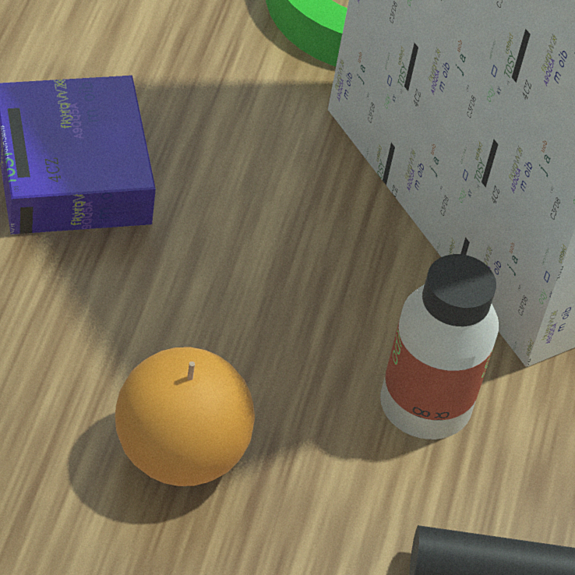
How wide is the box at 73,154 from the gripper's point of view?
I'd say 71 millimeters.
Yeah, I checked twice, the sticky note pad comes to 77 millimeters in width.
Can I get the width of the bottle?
Looks like 42 millimeters.
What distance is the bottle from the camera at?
885 millimeters or so.
